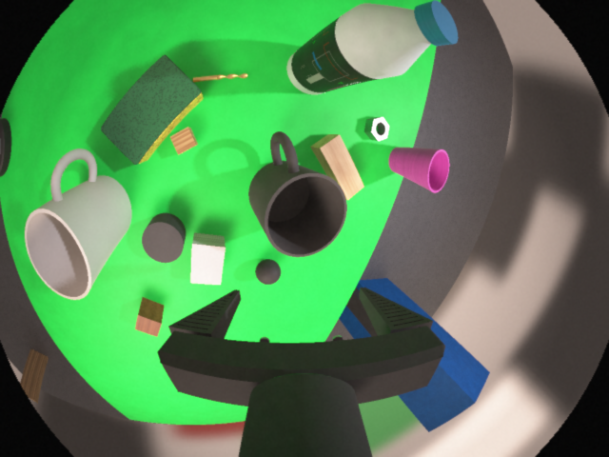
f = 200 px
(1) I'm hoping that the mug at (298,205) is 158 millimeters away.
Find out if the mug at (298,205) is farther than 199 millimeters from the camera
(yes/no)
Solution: Yes
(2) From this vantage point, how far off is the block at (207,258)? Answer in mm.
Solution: 216 millimeters
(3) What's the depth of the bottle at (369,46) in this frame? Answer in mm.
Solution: 88 millimeters
